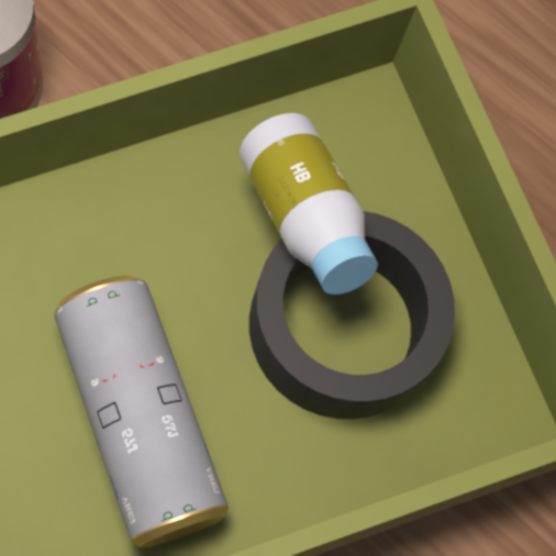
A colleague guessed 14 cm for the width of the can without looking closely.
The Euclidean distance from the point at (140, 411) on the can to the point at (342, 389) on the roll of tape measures 10.4 cm.
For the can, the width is 5.1 cm.
